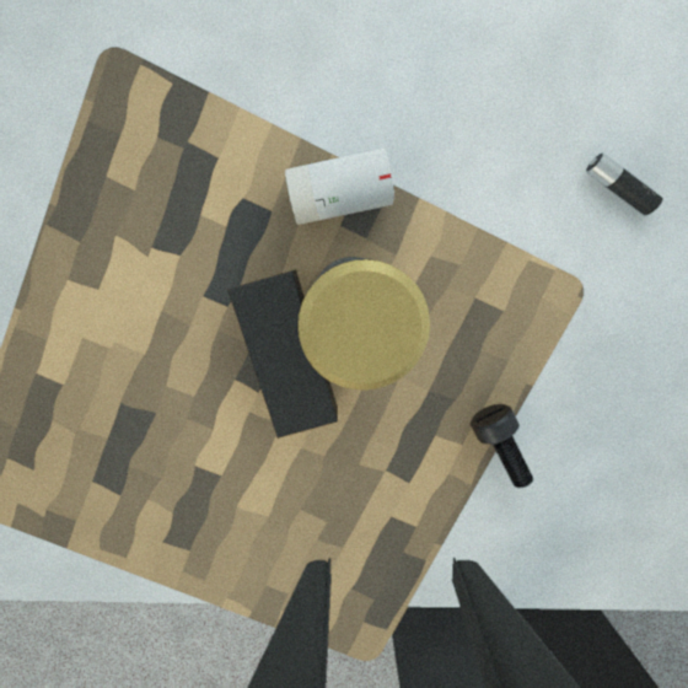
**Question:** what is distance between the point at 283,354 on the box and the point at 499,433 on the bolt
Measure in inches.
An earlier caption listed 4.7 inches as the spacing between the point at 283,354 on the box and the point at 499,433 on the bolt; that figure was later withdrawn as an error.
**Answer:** 6

